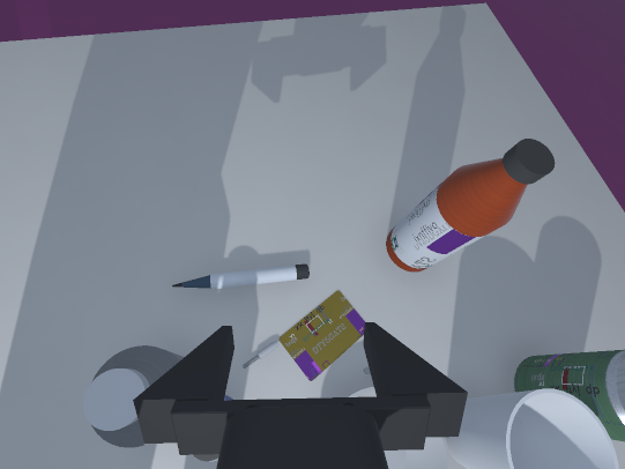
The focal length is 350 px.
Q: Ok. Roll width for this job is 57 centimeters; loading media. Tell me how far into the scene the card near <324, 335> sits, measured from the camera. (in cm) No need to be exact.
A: 36
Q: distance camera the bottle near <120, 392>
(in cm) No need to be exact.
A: 17
